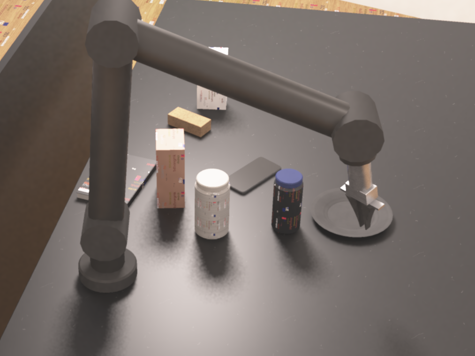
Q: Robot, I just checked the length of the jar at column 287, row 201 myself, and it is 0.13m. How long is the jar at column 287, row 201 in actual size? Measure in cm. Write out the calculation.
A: Real span = 13.0 cm, as given
So the length is 13.0 cm.
